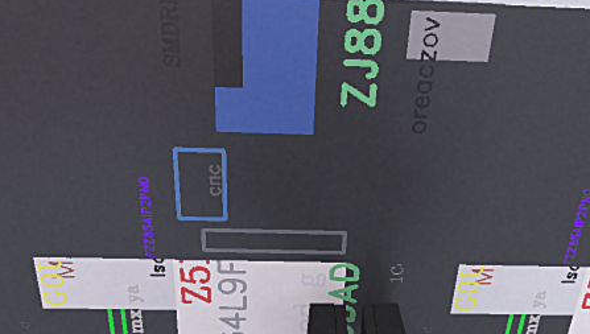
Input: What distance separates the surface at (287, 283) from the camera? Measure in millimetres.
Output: ~146 mm.
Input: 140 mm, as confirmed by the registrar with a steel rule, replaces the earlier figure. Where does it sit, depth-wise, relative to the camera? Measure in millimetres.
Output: 140 mm.
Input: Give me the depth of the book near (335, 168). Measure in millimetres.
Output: ~128 mm.
